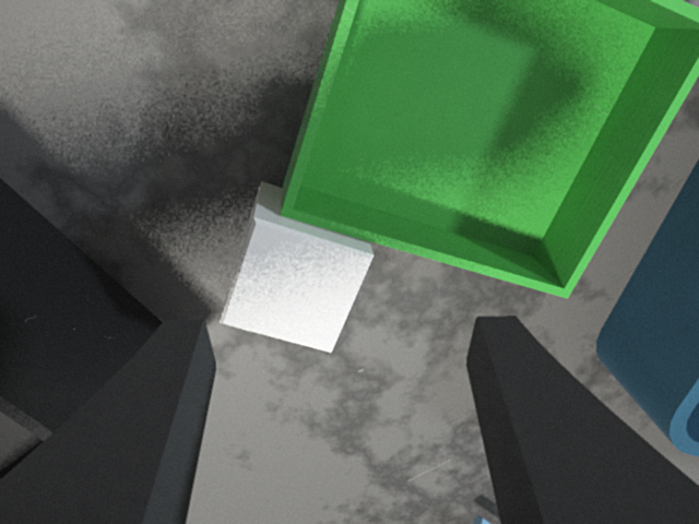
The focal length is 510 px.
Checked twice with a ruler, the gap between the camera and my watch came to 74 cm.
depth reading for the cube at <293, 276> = 15.9 cm
